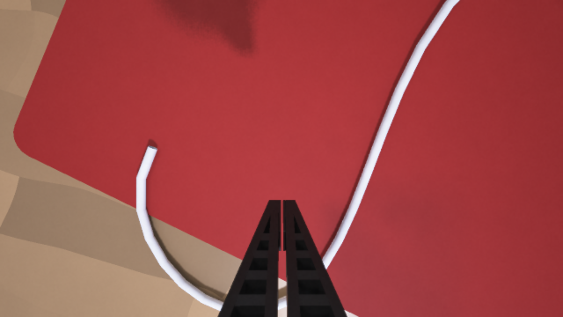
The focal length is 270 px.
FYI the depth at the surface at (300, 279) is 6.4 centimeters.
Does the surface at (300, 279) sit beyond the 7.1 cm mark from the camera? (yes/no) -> no
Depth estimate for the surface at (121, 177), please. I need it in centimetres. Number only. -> 17.7
